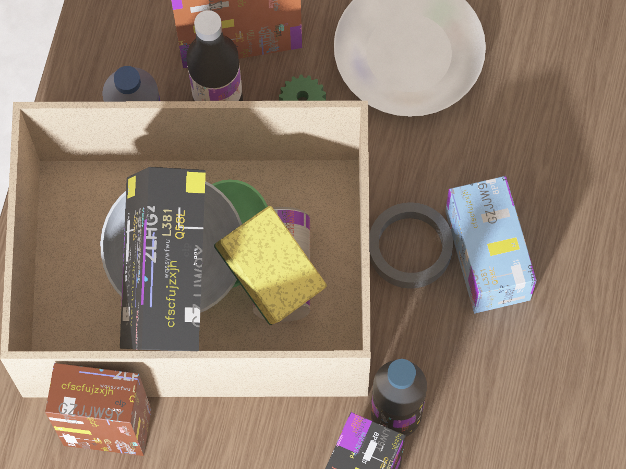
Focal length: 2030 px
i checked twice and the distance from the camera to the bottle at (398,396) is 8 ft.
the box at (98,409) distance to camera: 8 ft
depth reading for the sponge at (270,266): 8 ft
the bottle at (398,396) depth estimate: 8 ft
